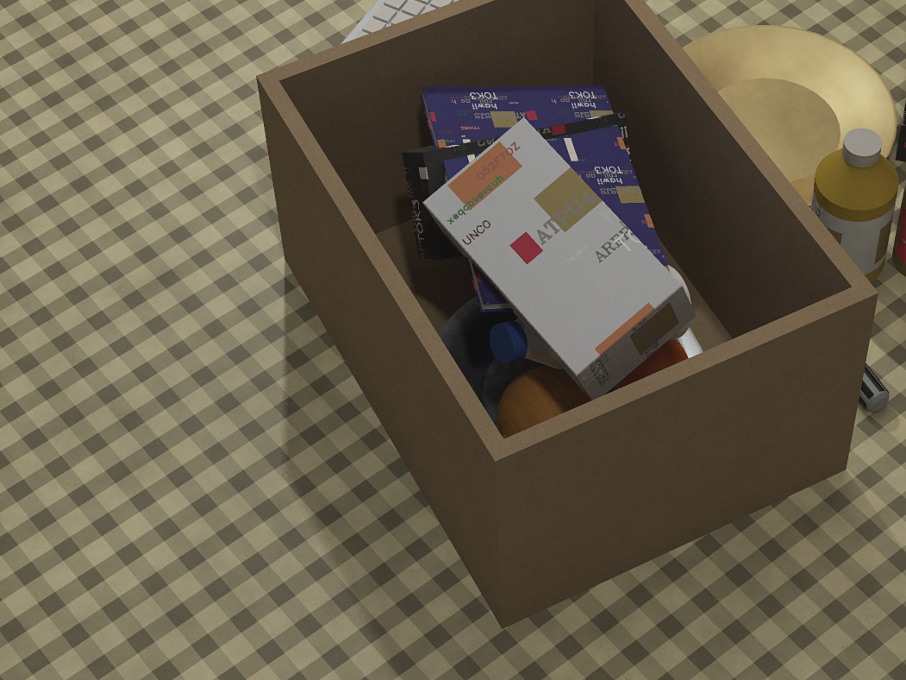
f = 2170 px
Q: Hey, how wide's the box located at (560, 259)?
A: 0.1 metres
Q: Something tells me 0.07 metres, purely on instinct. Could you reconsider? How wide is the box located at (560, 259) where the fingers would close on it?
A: 0.1 metres
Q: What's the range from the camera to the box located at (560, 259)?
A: 1.53 metres
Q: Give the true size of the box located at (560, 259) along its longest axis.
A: 0.19 metres
